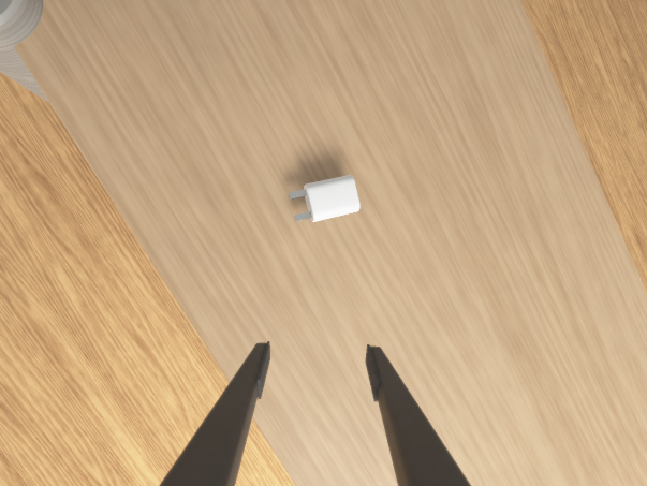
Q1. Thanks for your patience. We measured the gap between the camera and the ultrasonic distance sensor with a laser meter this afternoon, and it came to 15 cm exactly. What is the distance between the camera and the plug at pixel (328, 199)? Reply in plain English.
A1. The camera depth at the plug at pixel (328, 199) is 24.7 cm.

